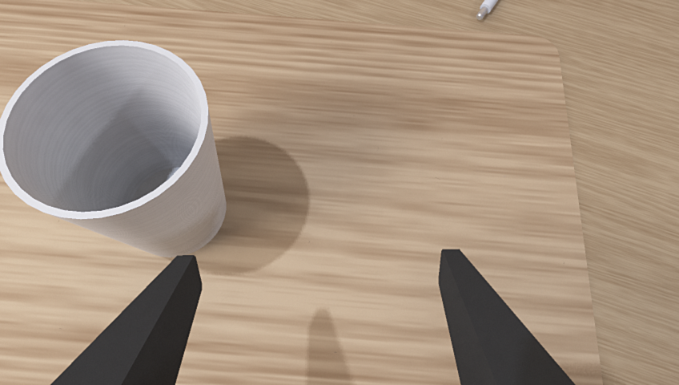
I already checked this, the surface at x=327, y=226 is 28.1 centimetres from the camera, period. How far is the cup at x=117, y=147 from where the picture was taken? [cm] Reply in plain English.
The cup at x=117, y=147 is at a depth of 25.5cm.
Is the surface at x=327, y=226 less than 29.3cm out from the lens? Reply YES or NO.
YES.
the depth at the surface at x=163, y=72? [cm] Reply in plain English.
The surface at x=163, y=72 sits 21.7cm from the camera.
